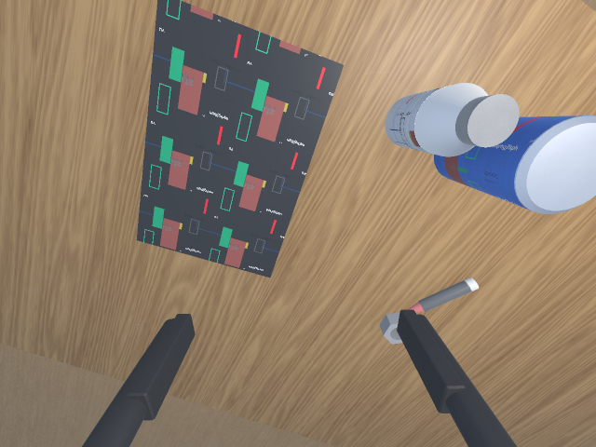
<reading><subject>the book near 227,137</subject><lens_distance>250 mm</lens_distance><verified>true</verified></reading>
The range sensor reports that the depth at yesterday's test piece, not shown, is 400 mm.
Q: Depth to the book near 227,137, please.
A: 250 mm from the camera.
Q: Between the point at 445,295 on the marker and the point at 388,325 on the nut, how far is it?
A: I get 88 mm.
